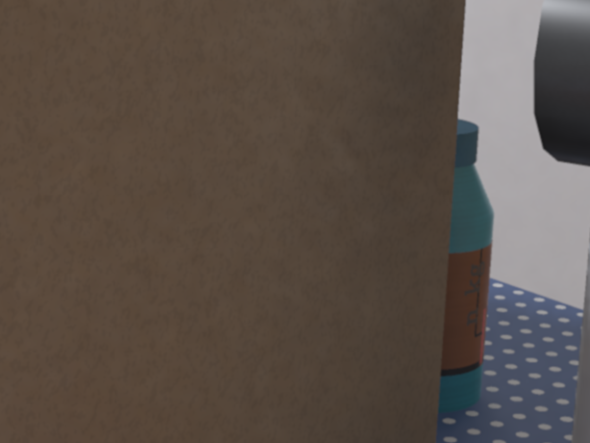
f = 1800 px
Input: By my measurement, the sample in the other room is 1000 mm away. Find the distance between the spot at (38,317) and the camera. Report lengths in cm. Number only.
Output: 42
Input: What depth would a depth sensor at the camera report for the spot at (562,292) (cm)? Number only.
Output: 331.6
